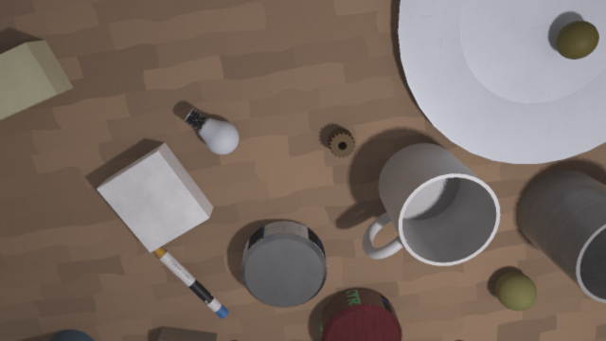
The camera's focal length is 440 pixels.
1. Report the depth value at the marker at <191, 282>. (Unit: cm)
46.3
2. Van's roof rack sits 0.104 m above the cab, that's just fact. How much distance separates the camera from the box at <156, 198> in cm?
41.2
